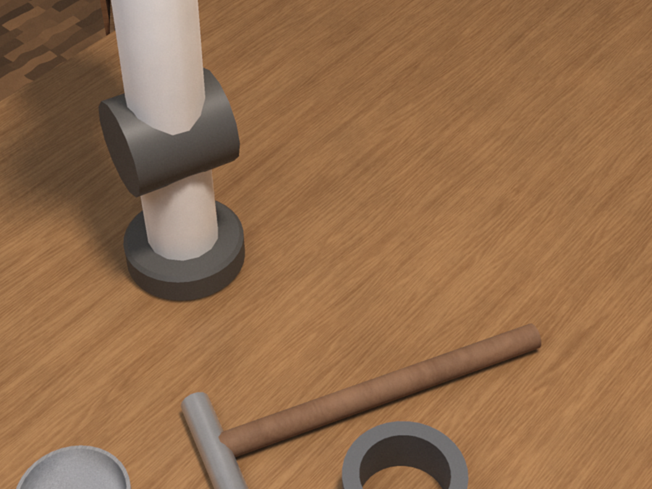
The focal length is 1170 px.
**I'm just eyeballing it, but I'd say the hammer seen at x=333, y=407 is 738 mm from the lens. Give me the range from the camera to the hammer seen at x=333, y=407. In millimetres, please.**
1042 mm

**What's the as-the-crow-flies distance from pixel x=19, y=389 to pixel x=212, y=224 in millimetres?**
239 mm

